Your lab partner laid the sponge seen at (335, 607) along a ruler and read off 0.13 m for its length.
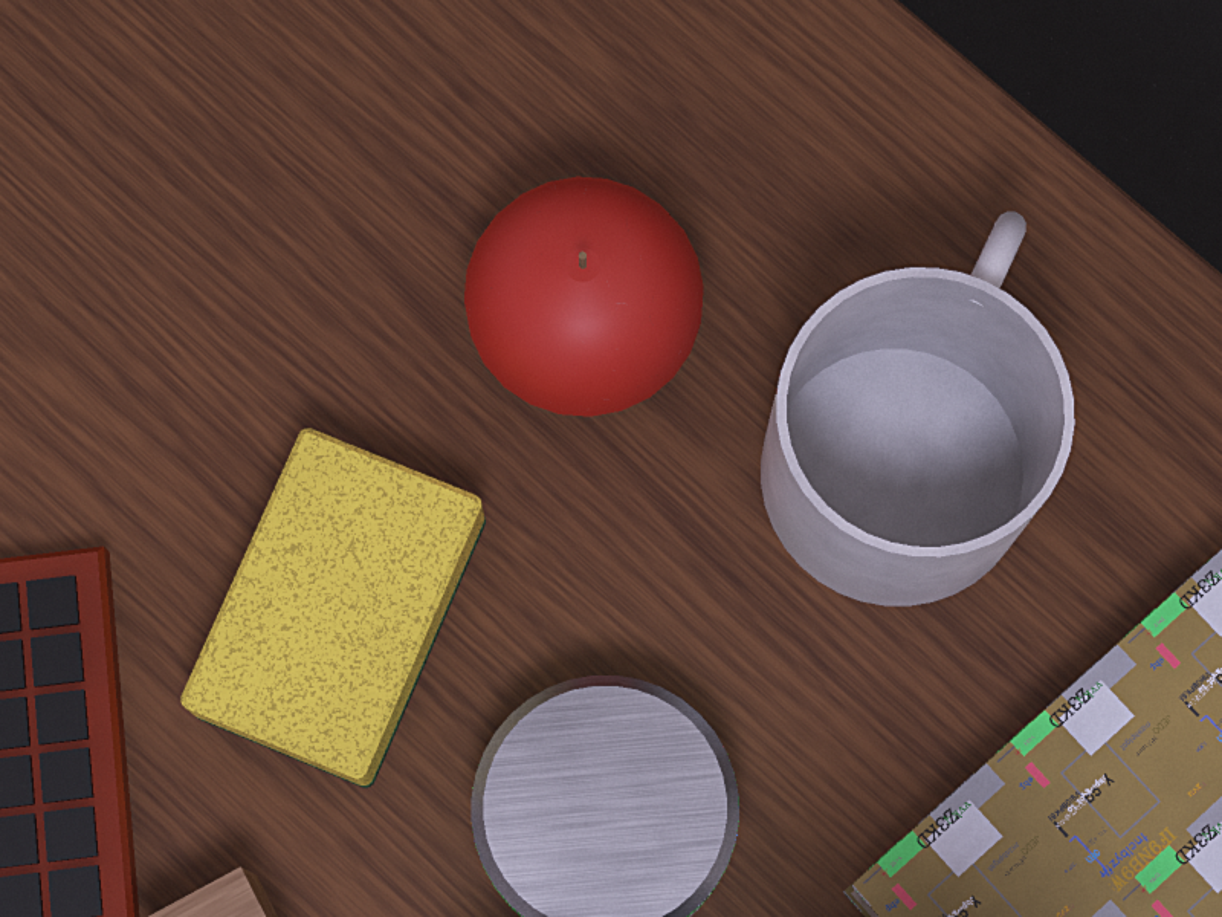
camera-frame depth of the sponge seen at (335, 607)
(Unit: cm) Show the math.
Real size = 13.0 cm (your figure)
Edges: (273, 749), (396, 463)
Apparent size = sqrt((396 - 273)^2 + (749 - 463)^2) = 311 px
Focal length ≈ 2650 px
Depth = focal length * real size / apparent size = 2650 * 13.0 / 311 = 110.8 cm
